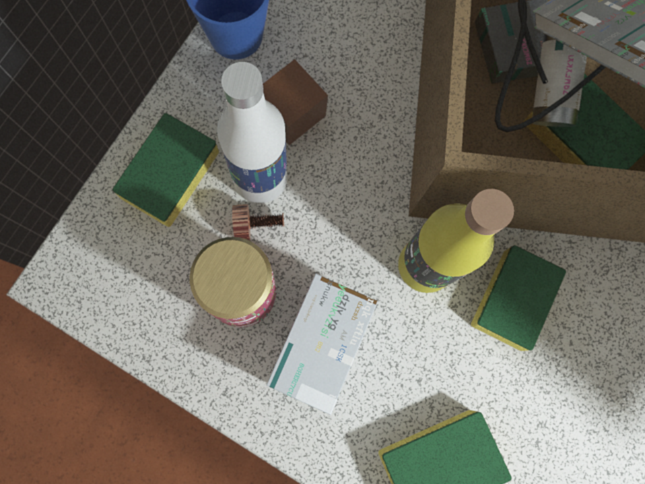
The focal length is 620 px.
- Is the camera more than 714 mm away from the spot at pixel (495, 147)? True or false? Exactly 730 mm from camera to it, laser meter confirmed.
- True
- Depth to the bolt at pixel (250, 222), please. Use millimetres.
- The camera is 676 mm from the bolt at pixel (250, 222).
